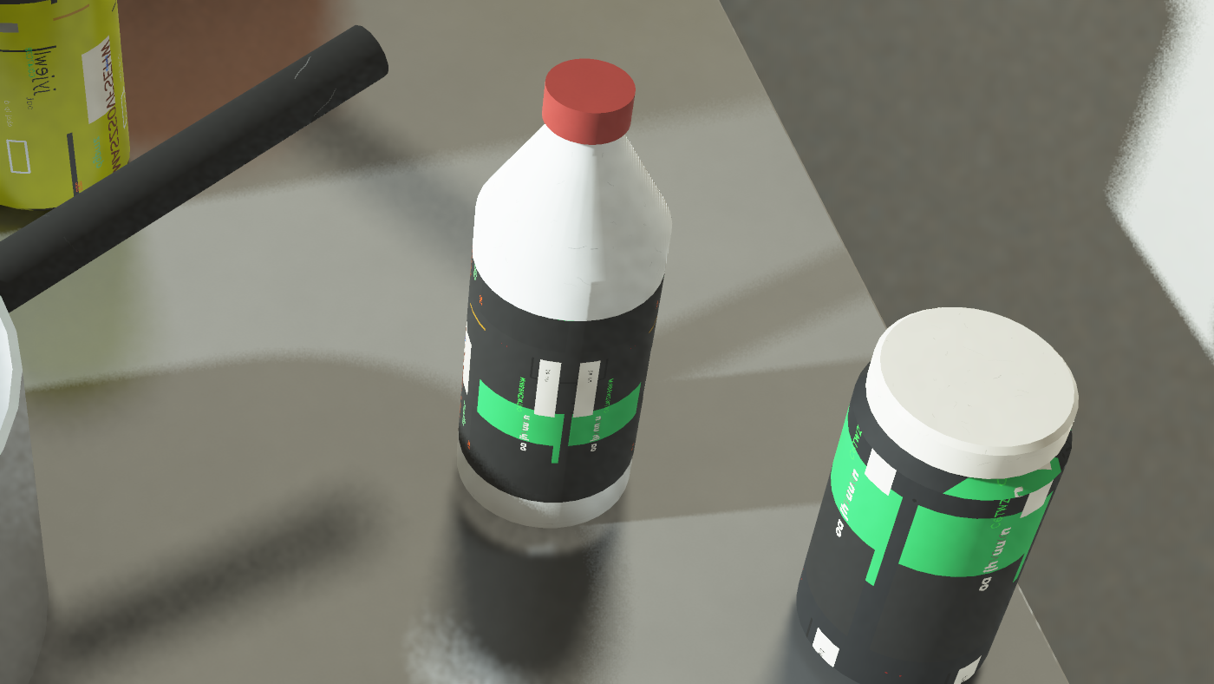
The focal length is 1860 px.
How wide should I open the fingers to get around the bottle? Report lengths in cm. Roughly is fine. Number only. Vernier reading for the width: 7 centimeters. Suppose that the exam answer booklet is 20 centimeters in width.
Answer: 7
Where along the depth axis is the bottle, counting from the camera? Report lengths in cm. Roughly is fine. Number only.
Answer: 66
